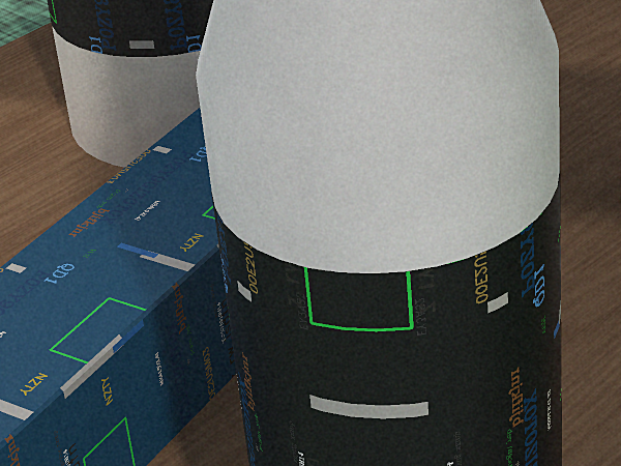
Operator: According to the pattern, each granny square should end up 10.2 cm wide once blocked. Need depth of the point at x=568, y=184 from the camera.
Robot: 49.5 cm
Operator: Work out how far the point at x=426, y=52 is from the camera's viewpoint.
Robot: 25.1 cm
